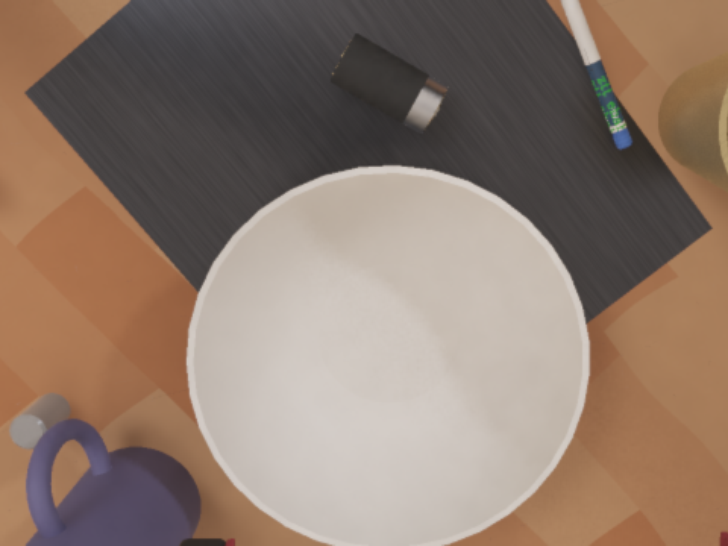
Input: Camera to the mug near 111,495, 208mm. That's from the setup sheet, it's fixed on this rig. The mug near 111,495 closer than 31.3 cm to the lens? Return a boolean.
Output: true
